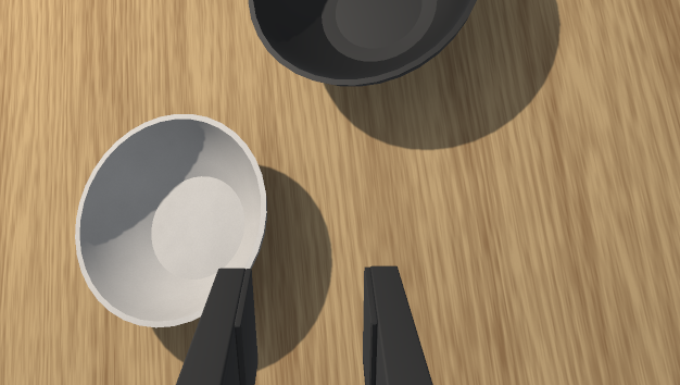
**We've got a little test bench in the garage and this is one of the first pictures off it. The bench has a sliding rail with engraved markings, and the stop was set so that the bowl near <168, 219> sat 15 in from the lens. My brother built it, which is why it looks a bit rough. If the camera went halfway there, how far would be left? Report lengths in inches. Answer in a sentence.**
It works out to 7.5 in.

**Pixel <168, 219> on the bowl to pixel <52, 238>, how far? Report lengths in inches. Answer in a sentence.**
It comes to 3.6 in.

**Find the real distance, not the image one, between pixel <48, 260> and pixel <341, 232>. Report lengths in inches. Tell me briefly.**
Straight line: 8 in.

